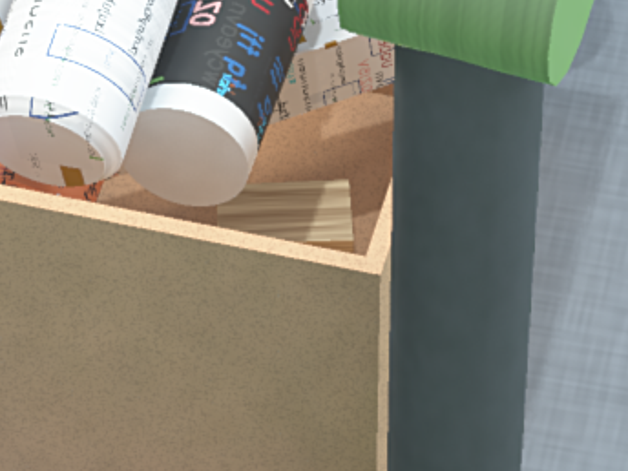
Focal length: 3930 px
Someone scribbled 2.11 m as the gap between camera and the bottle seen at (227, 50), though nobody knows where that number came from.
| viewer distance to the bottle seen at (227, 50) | 1.7 m |
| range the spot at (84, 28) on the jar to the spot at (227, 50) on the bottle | 0.08 m |
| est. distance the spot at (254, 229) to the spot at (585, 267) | 0.16 m |
